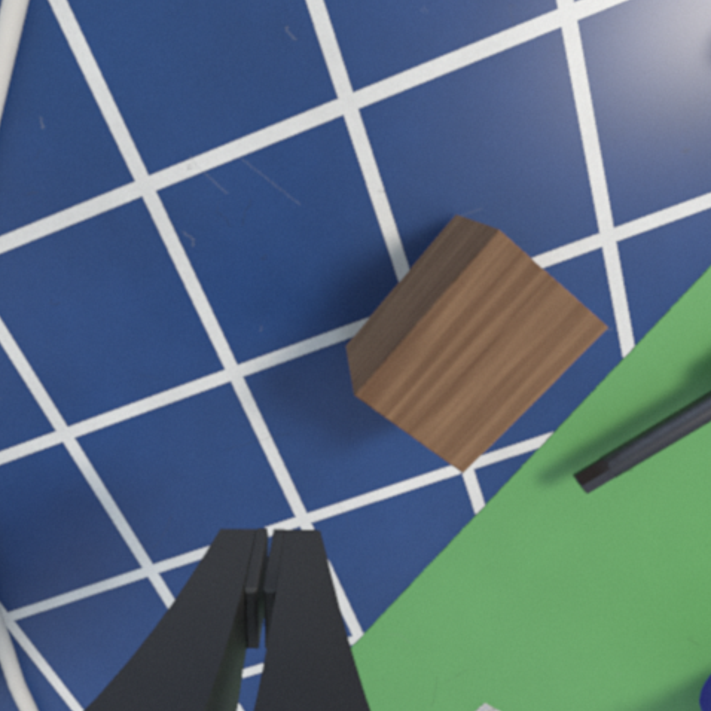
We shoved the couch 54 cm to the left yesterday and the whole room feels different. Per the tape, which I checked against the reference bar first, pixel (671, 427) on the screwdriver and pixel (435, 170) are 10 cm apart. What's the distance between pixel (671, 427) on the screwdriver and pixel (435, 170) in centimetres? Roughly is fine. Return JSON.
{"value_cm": 10}
